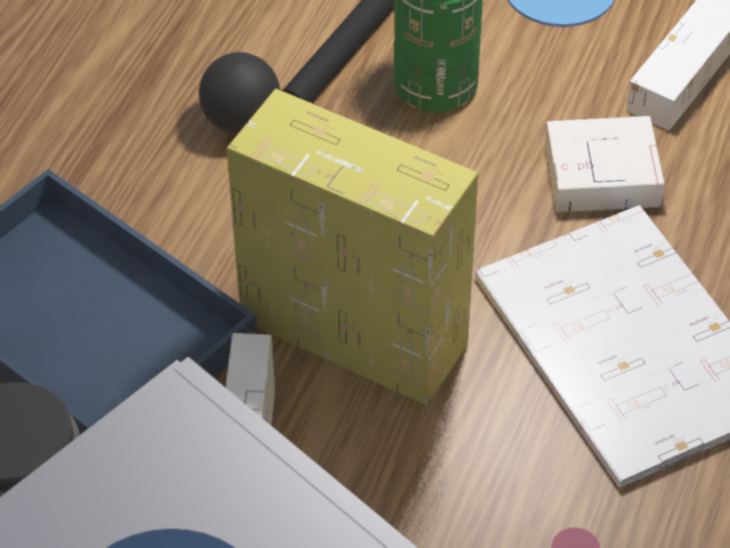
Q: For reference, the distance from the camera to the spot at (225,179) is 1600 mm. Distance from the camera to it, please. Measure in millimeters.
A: 1600 mm.
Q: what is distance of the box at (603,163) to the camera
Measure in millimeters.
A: 1572 mm.
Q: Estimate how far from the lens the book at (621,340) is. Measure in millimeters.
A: 1487 mm.
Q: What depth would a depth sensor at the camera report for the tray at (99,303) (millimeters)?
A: 1519 mm.
